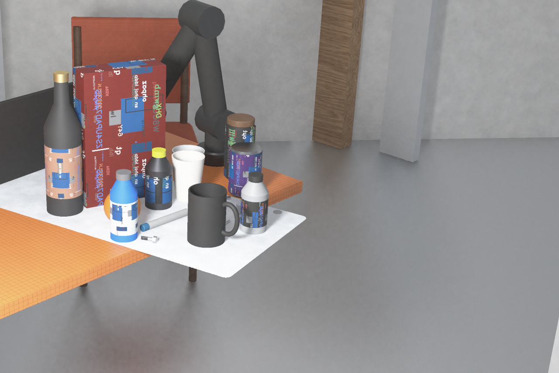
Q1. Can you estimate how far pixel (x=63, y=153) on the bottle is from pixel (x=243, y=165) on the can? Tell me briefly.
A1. approx 1.3 feet

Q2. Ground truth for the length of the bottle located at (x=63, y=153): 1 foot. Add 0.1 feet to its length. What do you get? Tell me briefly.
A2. Going by the figure you gave, it's 1.1 feet.

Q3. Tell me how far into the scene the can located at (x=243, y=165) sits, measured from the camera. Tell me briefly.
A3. 6.8 feet from the camera.

